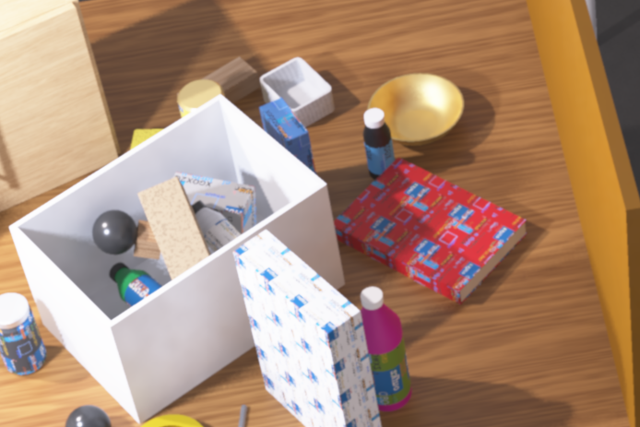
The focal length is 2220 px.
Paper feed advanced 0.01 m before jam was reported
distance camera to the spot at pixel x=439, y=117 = 3.54 m
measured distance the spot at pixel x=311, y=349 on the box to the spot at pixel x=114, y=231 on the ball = 0.43 m
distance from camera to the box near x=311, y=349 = 2.96 m
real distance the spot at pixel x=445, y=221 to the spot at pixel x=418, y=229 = 0.04 m
